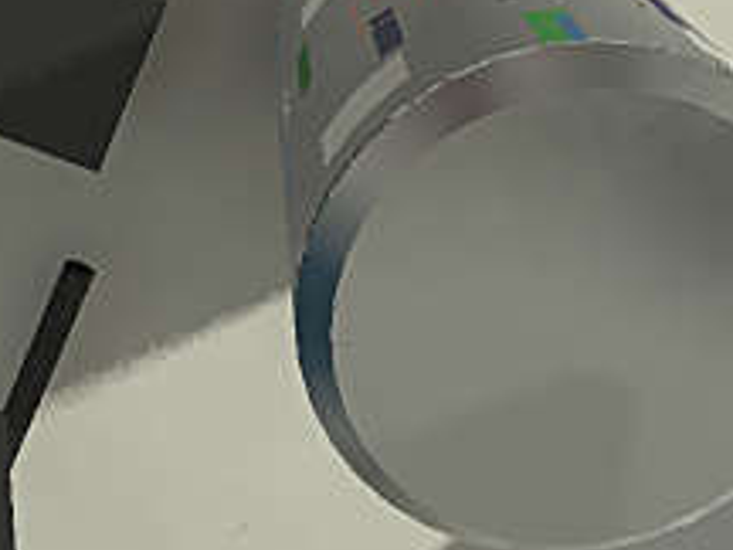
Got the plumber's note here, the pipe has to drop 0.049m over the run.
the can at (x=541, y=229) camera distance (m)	0.17
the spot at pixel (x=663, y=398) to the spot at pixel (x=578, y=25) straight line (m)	0.04
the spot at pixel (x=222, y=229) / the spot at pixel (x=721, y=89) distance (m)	0.15
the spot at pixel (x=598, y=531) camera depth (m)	0.19
